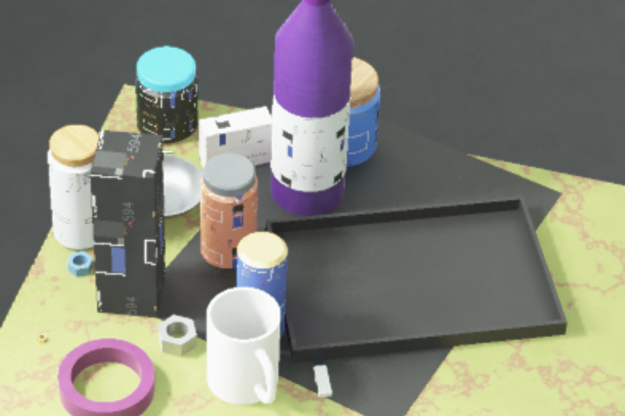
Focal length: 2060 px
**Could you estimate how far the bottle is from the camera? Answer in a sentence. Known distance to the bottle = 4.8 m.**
In camera coordinates, the bottle has a depth of 4.8 m.

